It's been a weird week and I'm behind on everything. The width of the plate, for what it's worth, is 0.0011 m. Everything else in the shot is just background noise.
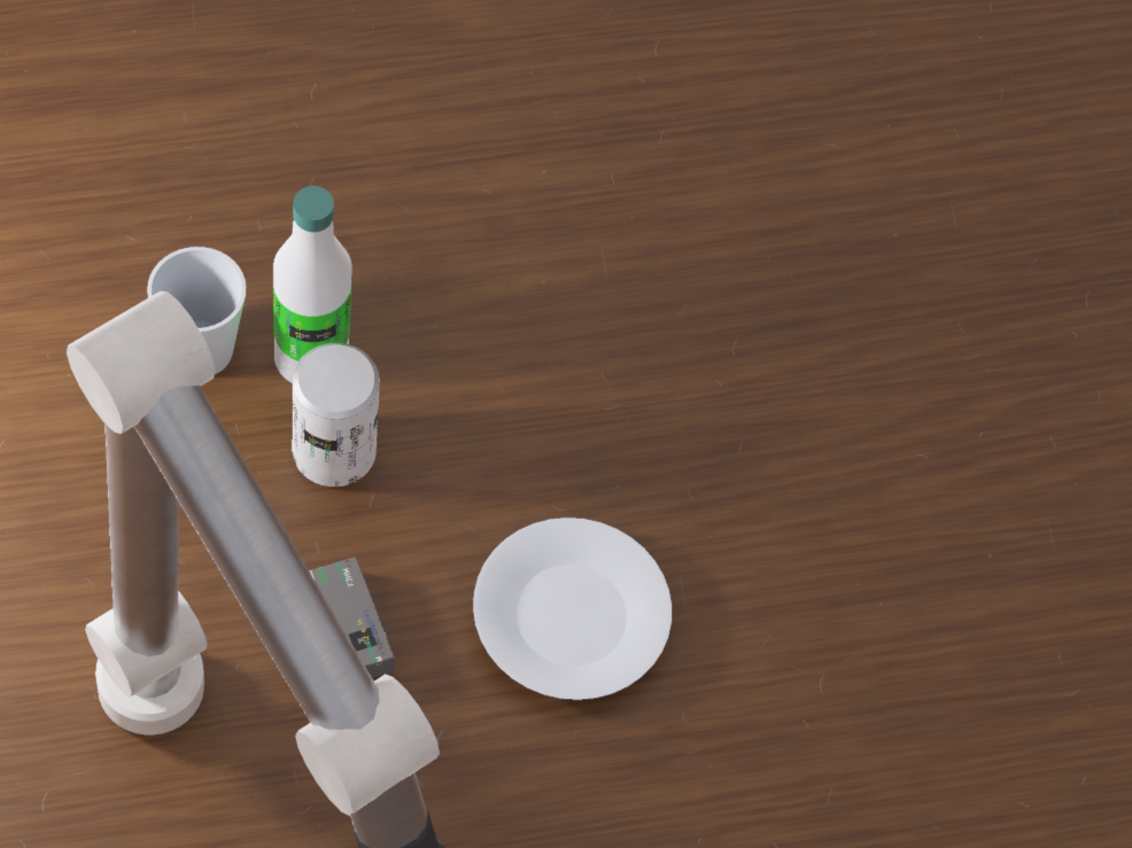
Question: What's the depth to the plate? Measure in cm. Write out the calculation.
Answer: 0.0011 m can't be right, so I'll go by the picture.
Real span ~ 15.1 cm
Edges: (480, 571), (663, 645)
Span in pixels = sqrt((663 - 480)**2 + (645 - 571)**2) = 197 px
Focal length ~ 3090 px
Distance = focal length * real span / span in pixels = 3090 * 15.1 / 197 = 236.8 cm
